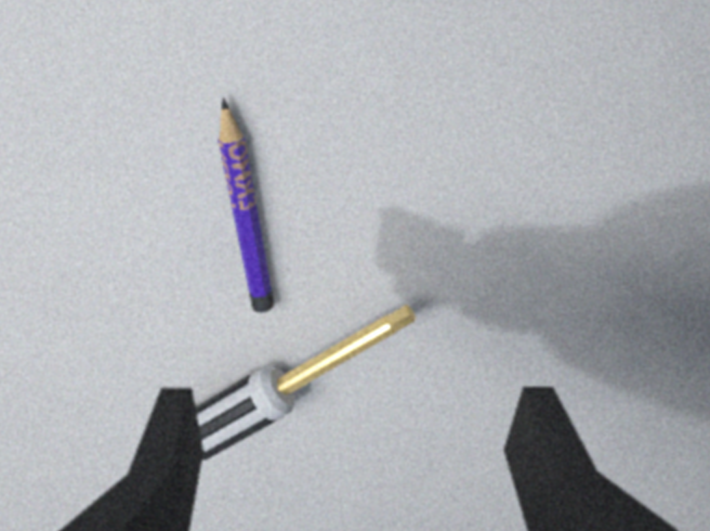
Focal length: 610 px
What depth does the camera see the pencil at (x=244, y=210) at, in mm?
225 millimetres

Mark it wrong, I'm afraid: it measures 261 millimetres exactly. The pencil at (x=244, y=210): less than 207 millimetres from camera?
No

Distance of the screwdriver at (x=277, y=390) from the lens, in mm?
307 millimetres

